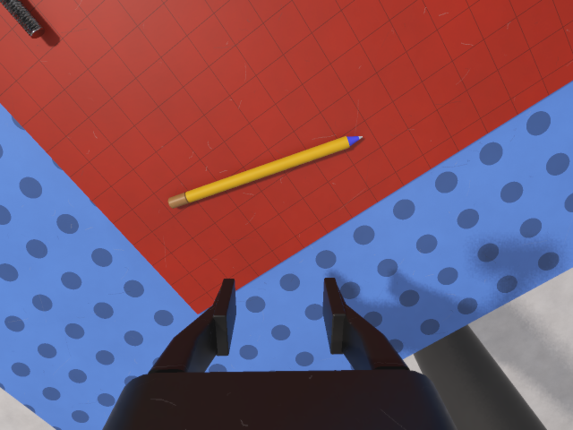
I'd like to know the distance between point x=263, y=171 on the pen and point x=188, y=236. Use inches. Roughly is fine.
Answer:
Around 3in, point to point.
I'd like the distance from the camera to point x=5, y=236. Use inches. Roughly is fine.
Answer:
Point x=5, y=236 sits about 11in away.
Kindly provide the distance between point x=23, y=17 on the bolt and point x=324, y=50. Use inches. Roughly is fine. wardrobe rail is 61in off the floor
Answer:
Around 7in.
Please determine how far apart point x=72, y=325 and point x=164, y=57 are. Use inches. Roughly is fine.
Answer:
Approximately 9in.
